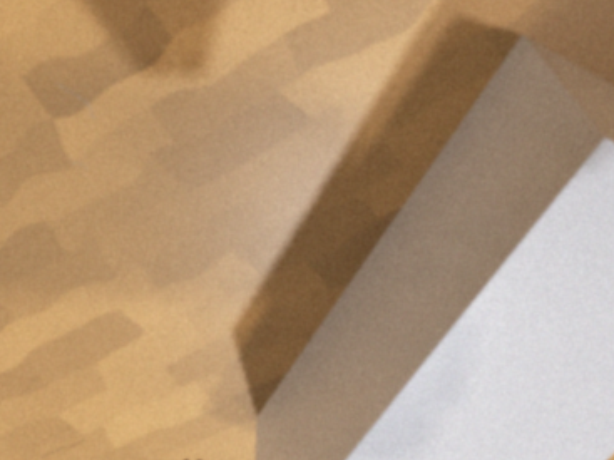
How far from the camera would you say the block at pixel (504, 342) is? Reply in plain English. In camera coordinates, the block at pixel (504, 342) has a depth of 13.2 centimetres.
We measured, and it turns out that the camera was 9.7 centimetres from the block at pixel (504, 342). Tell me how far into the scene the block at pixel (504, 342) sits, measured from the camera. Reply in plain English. The depth at the block at pixel (504, 342) is 9.7 centimetres.
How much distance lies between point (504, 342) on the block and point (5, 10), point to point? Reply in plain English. In the real scene, point (504, 342) on the block and point (5, 10) are separated by 7.7 centimetres, point to point.
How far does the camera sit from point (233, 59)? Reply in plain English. The z-distance from the camera to point (233, 59) is 11.4 centimetres.
